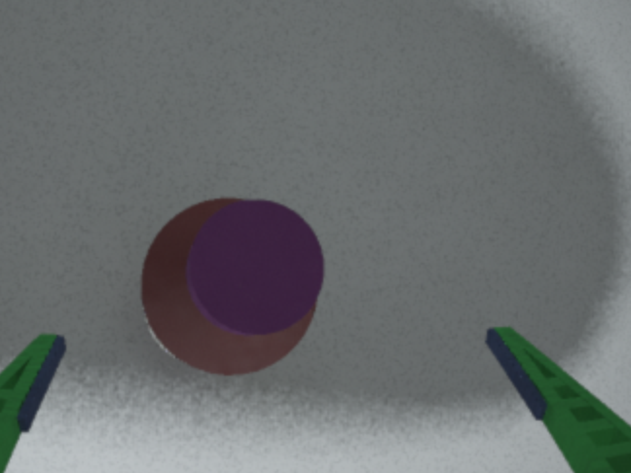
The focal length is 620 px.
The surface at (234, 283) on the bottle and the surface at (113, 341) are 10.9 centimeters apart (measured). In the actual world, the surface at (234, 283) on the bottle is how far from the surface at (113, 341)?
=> Straight line: 10.9 centimeters.
